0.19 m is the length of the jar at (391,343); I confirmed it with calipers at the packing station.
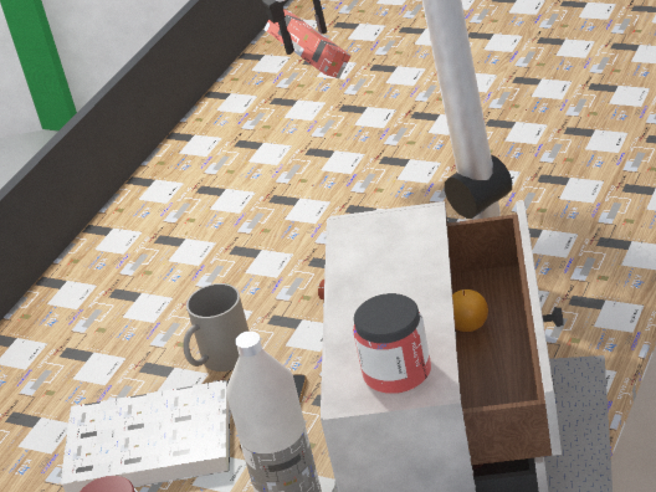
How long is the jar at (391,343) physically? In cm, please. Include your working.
True size = 19.0 cm, as given
So the length is 19.0 cm.
